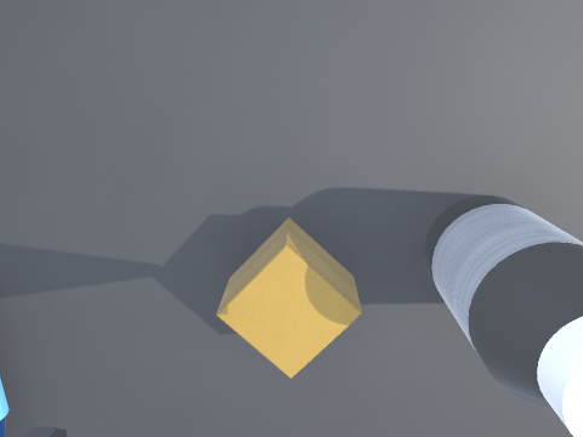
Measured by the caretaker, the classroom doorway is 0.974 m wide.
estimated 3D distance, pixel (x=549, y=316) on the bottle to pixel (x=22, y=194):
0.198 m
